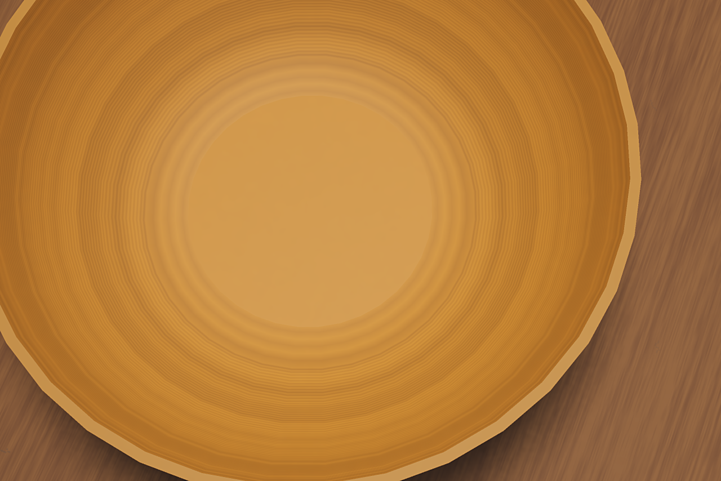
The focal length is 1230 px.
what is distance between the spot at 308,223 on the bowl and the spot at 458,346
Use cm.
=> 6.2 cm
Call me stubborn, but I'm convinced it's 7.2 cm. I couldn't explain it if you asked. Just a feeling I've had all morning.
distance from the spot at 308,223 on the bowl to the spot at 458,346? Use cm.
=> 6.2 cm
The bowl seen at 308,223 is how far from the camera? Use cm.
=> 38.8 cm
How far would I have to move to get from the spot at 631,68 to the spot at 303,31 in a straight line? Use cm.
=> 10.8 cm
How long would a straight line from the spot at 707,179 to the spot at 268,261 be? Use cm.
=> 14.2 cm
